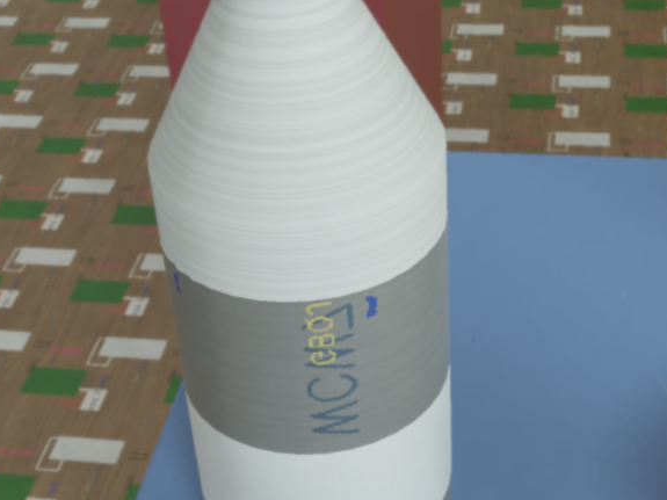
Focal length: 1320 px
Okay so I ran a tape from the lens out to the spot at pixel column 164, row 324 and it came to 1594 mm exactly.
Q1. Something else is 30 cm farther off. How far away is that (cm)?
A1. 189.4 cm

